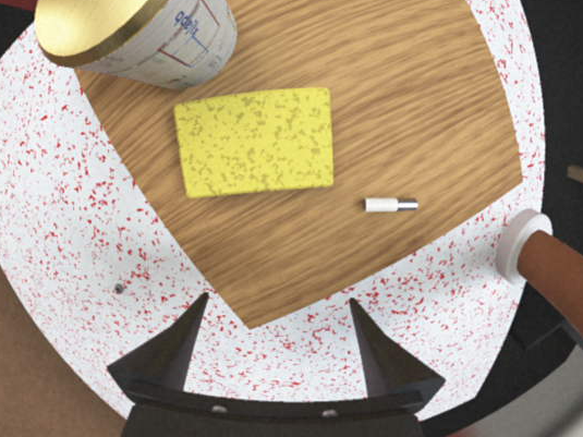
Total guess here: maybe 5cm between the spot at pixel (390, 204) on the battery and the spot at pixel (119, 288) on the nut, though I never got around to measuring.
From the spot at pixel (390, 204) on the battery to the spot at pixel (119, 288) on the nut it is 26cm.
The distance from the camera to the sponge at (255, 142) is 14.8cm.
